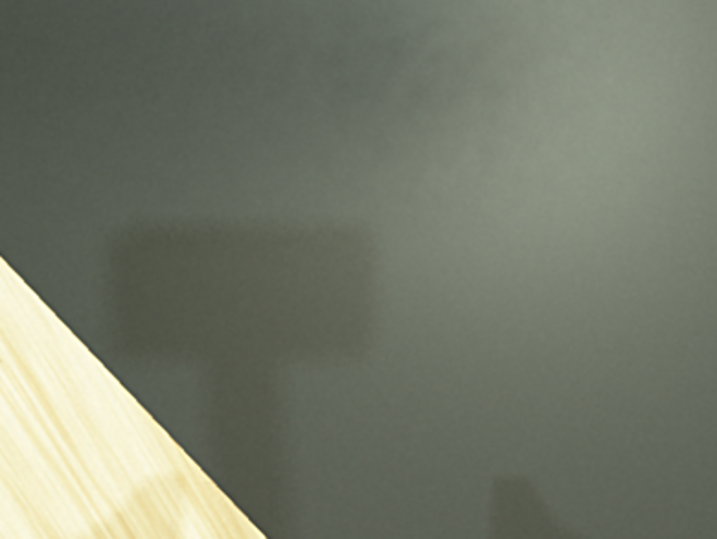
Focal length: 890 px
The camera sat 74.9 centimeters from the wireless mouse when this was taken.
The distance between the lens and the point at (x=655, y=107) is 25.2 centimeters.
